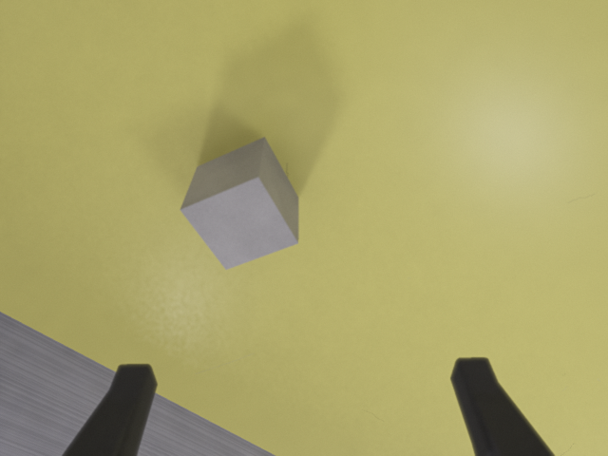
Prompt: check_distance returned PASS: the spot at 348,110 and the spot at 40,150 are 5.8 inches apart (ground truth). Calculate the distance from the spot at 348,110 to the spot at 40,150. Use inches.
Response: 5.8

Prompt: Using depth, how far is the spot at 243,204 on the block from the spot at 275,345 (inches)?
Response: 5.7

